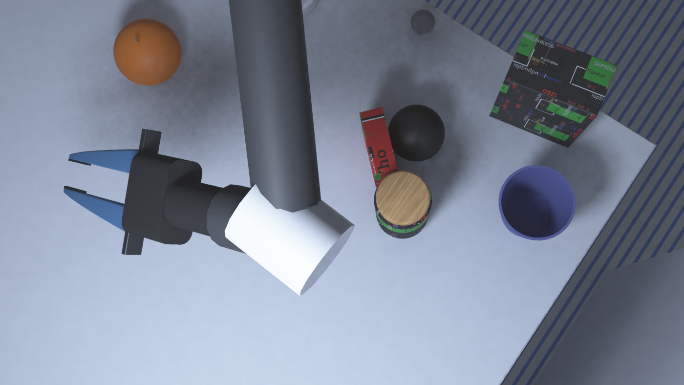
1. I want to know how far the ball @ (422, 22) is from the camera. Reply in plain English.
Relative to the camera, the ball @ (422, 22) sits at a depth of 102 cm.
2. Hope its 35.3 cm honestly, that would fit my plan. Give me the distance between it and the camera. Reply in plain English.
The depth of the ball @ (422, 22) is 102 cm.
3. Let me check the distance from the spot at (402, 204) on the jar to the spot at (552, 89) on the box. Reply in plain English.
From the spot at (402, 204) on the jar to the spot at (552, 89) on the box it is 19.4 cm.
